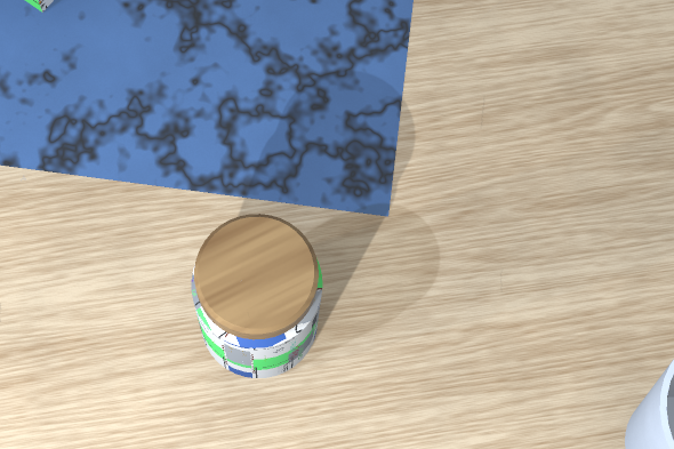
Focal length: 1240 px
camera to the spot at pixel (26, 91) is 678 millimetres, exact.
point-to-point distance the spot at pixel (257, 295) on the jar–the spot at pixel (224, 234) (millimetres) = 32
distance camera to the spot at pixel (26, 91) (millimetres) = 678
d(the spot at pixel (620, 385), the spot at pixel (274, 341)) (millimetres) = 196
